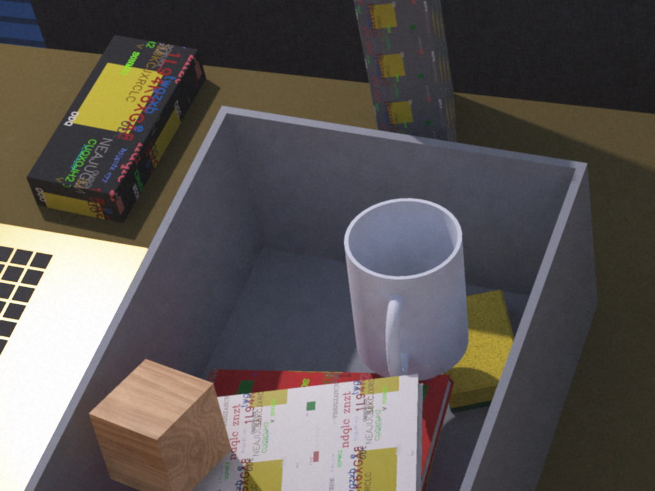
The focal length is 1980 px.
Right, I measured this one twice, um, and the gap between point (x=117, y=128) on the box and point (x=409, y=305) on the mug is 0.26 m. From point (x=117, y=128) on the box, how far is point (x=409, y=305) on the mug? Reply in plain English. Straight line: 0.26 m.
